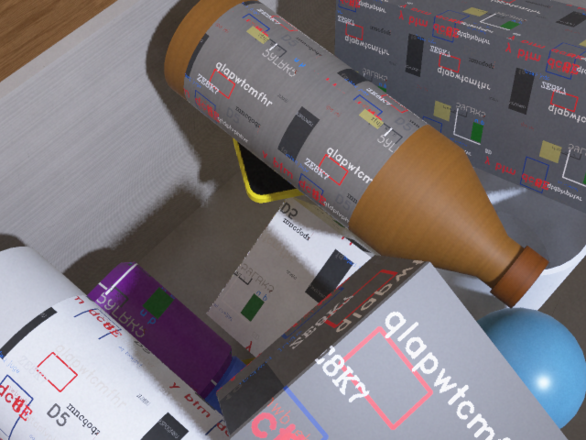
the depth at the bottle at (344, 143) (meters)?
0.328 m
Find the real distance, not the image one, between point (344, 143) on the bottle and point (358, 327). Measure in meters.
0.111 m
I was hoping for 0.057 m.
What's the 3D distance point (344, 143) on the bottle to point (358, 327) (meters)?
0.111 m
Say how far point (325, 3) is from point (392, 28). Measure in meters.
0.159 m
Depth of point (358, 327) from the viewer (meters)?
0.248 m
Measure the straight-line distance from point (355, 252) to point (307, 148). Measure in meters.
0.107 m
